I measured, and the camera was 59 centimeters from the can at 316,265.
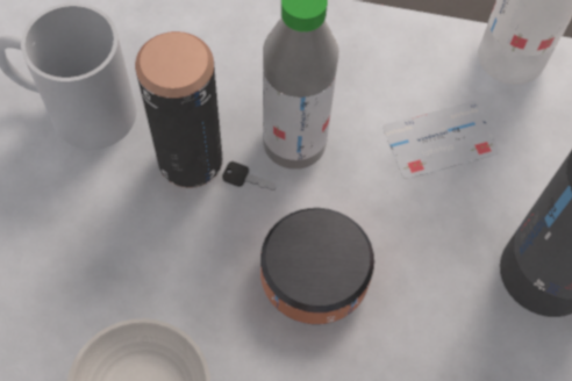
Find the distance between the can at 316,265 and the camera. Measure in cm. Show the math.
Depth = 59.0 cm (from the question)
Answer: 59.0 cm
